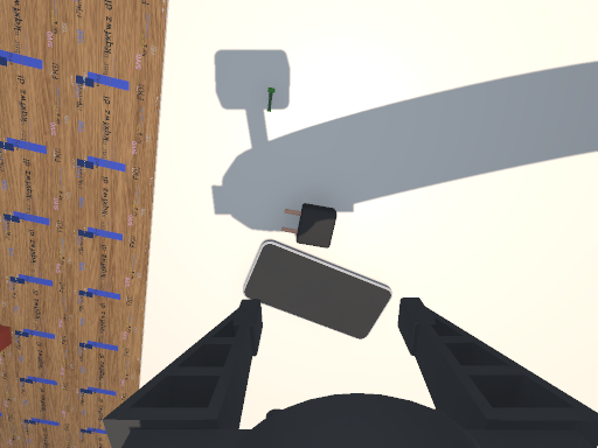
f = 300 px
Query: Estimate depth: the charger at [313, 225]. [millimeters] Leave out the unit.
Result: 282
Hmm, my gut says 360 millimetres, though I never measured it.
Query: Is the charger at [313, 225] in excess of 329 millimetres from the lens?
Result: no
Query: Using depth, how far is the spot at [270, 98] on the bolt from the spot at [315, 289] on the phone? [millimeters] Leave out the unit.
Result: 193
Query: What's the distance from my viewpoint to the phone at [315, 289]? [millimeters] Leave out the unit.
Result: 318
